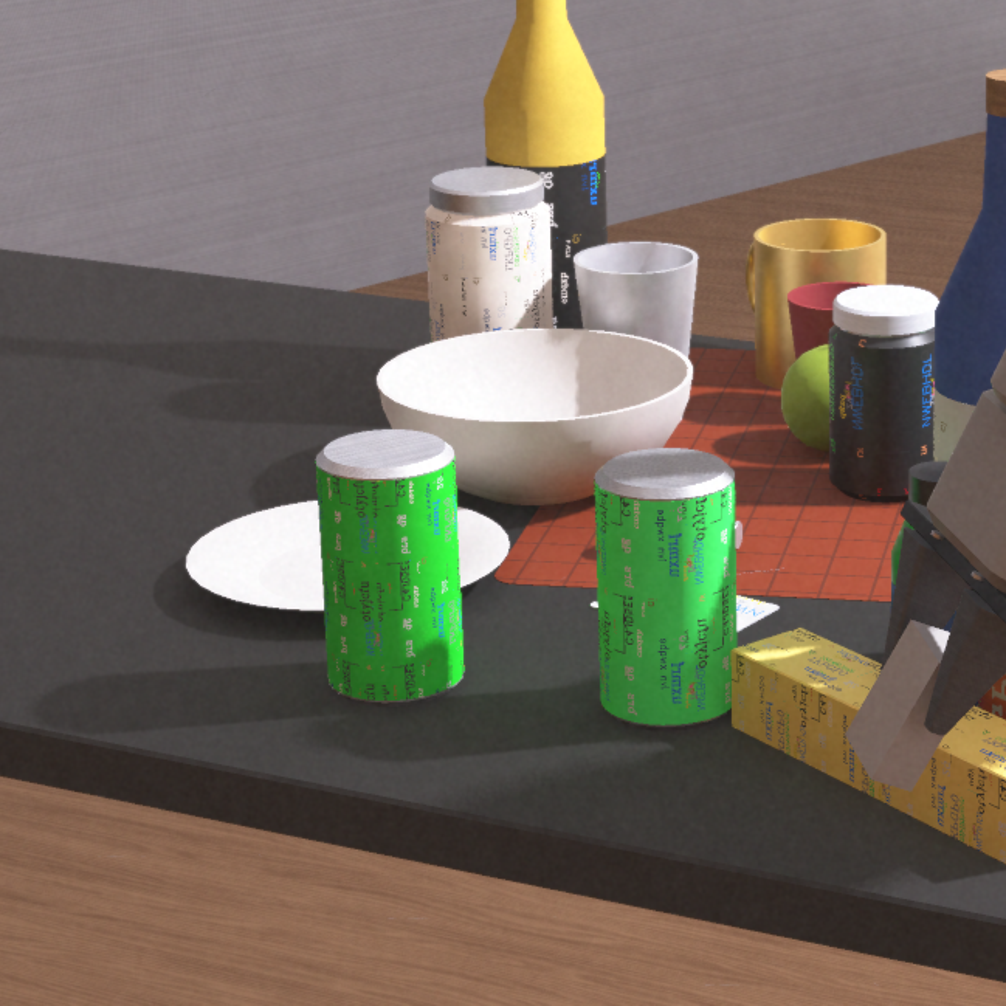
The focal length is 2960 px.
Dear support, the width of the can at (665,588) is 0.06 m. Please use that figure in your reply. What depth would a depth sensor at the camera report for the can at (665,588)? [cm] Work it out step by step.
Actual size = 6.0 cm (given)
Edge pixels: (598, 590), (736, 588)
Apparent size = sqrt((736 - 598)^2 + (590 - 588)^2) = 138 px
Distance from the camera = focal length * actual size / apparent size = 2960 * 6.0 / 138 = 128.7 cm
